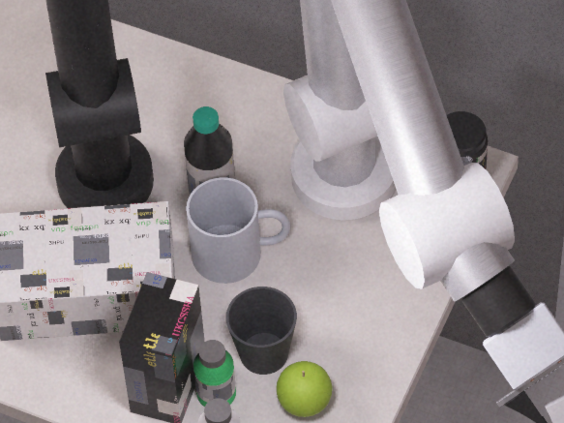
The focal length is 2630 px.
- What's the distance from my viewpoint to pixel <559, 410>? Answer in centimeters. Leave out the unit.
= 271
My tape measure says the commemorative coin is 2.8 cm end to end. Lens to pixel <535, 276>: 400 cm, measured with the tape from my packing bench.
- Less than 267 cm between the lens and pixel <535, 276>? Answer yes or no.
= No.
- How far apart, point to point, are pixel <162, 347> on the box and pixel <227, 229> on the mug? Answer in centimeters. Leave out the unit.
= 32
